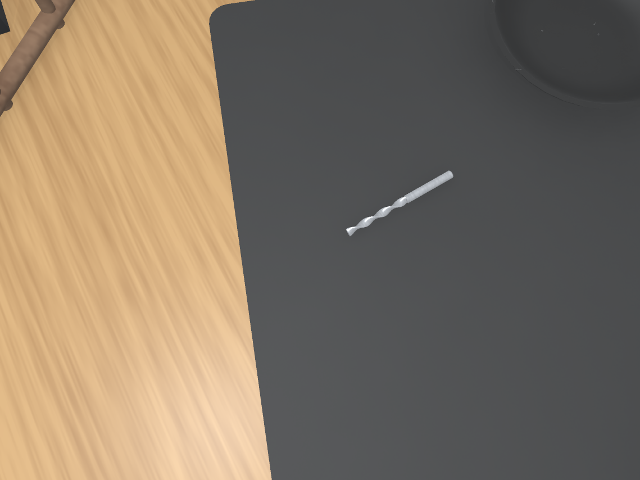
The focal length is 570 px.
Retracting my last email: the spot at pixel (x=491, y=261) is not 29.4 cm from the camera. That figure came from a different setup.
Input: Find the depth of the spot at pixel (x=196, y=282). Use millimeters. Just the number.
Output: 251
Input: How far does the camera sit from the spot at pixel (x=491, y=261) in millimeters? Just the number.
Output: 255
